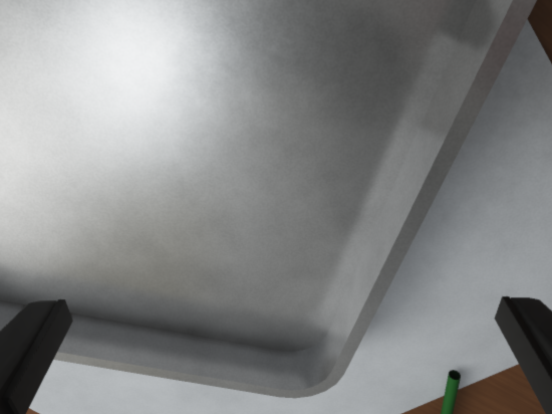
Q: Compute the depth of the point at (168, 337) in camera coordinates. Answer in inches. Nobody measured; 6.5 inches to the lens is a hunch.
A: 7.9
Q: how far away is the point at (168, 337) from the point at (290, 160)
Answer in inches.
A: 4.1
